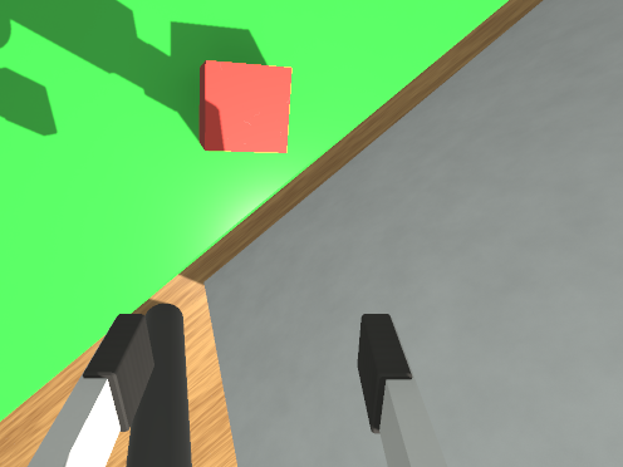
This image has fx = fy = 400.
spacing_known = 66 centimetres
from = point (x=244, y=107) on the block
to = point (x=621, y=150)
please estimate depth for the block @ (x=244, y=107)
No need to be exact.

23 centimetres

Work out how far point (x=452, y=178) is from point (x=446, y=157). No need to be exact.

10 centimetres

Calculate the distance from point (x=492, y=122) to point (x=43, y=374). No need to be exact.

94 centimetres

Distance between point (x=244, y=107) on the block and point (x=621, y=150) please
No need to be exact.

66 centimetres

